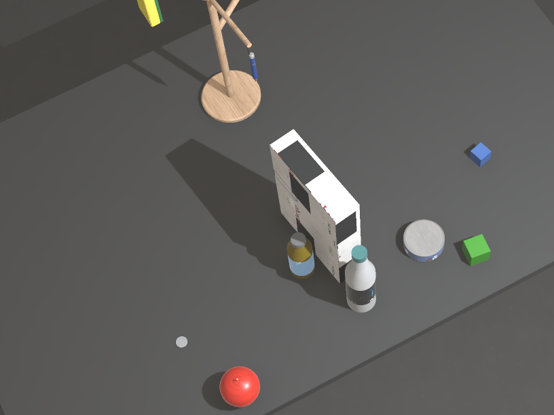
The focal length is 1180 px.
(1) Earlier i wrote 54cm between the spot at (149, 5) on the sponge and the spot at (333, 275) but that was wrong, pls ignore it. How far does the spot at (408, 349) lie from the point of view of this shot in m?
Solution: 3.11
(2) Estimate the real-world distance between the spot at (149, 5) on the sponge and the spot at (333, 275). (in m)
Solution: 0.67
